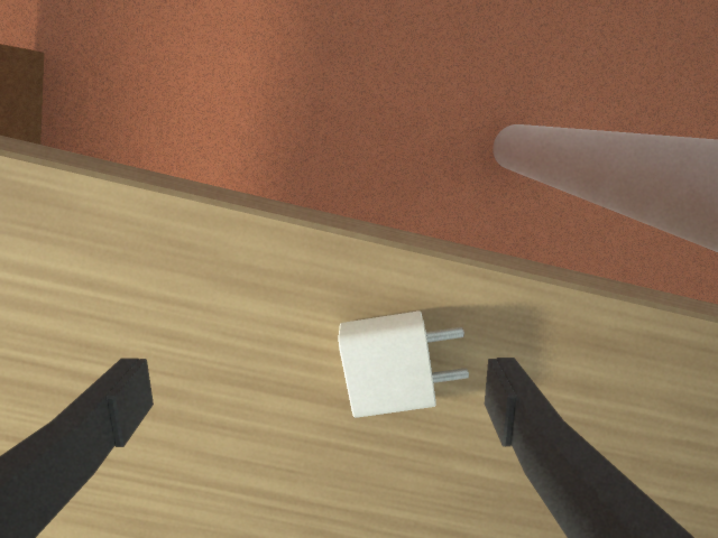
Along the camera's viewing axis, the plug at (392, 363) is 8 inches out.
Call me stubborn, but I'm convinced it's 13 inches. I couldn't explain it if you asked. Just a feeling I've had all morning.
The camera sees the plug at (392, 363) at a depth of 8 inches.
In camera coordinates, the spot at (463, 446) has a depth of 9 inches.
